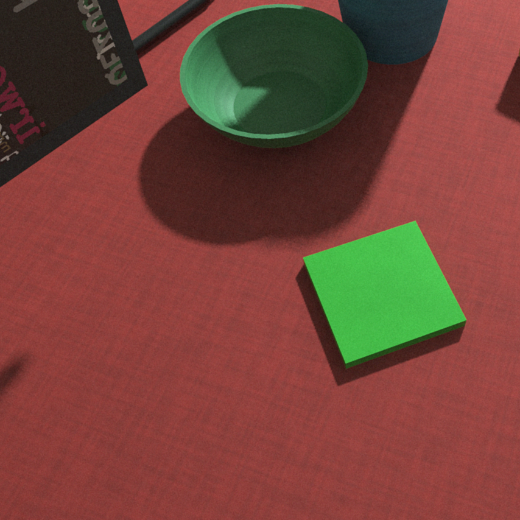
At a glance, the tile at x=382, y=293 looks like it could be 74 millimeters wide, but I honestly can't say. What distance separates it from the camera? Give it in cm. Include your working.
Actual size: about 6.6 cm
Opposite edges: (324, 313), (441, 271)
Apparent size = sqrt((441 - 324)^2 + (313 - 271)^2) = 124 px
Focal length: about 720 px
Distance from the camera = focal length * actual size / apparent size = 720 * 6.6 / 124 = 38.3 cm
